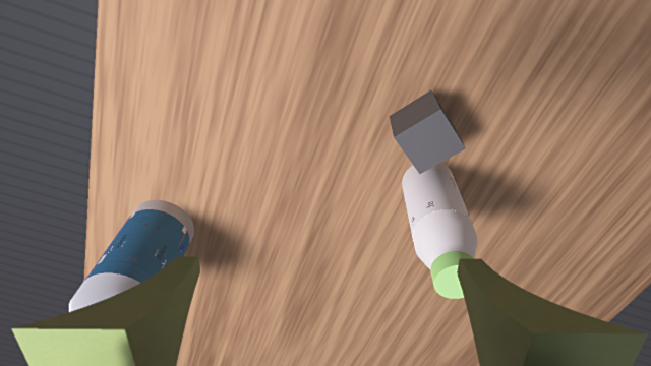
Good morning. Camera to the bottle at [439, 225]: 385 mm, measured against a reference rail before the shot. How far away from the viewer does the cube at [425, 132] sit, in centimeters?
40.6 cm
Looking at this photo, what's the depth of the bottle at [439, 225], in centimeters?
38.5 cm
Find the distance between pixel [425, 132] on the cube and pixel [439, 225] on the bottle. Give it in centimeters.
8.8 cm
